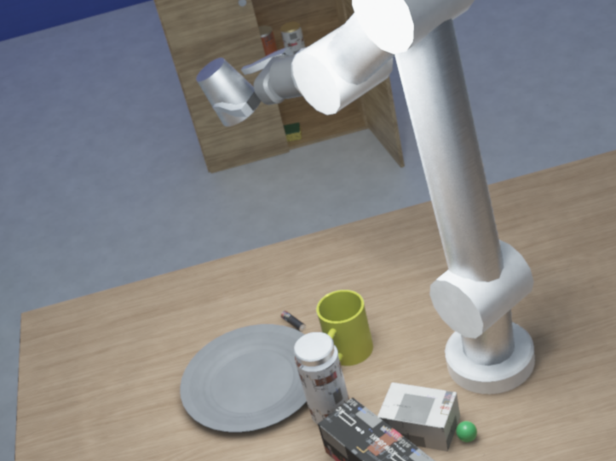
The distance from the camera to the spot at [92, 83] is 14.2 feet.
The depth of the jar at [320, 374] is 4.8 feet.
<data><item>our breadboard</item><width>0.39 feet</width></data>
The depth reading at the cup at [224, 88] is 5.6 feet.
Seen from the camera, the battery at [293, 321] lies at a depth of 5.6 feet.
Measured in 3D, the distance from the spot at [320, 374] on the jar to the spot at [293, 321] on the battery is 0.8 feet.
